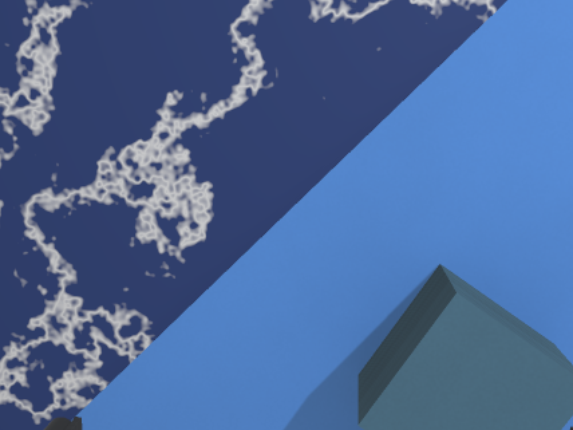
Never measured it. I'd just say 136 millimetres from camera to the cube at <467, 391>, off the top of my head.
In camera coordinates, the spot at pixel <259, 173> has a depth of 197 millimetres.
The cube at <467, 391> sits 162 millimetres from the camera.
